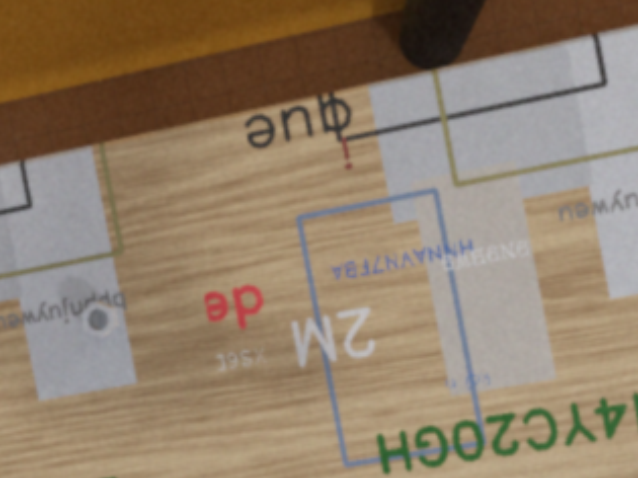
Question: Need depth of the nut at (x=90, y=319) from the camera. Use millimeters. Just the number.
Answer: 357

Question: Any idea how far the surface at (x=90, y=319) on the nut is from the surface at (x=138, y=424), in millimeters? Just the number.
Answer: 48

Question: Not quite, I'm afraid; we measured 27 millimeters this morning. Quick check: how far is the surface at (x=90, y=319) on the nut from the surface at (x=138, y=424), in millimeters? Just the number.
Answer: 27

